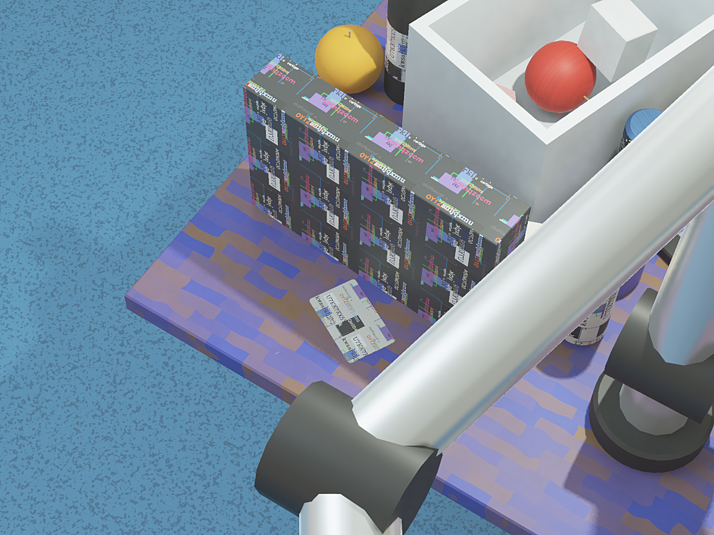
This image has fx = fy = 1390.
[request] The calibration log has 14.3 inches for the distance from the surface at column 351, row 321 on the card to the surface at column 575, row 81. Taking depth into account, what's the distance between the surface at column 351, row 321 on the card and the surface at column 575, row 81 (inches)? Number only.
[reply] 14.3
